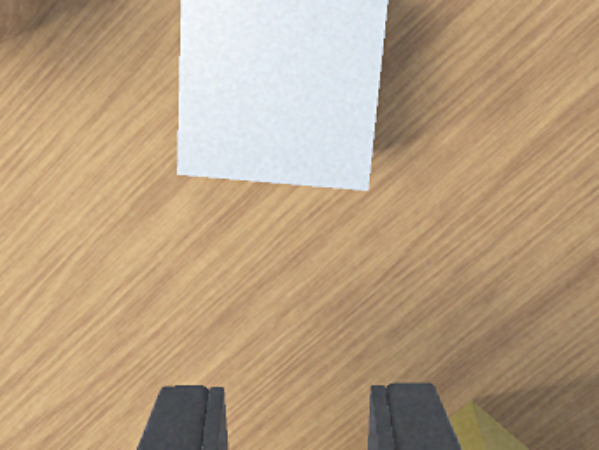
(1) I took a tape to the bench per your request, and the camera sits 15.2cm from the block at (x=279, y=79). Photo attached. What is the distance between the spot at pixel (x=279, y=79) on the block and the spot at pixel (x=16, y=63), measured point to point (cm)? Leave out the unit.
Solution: 7.2
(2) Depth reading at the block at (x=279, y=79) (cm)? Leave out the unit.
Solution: 15.2
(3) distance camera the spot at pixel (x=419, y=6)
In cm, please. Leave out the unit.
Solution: 18.2
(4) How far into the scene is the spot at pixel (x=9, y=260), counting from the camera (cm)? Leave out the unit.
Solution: 20.3
